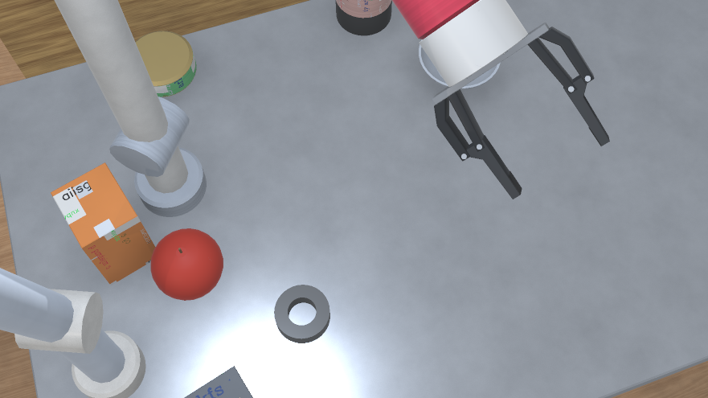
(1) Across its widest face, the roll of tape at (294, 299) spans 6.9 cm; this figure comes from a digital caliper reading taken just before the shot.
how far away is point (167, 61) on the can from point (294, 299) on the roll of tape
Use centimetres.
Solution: about 39.6 cm
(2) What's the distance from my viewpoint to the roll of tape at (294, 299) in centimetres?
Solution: about 107.8 cm
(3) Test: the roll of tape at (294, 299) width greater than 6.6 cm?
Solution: yep
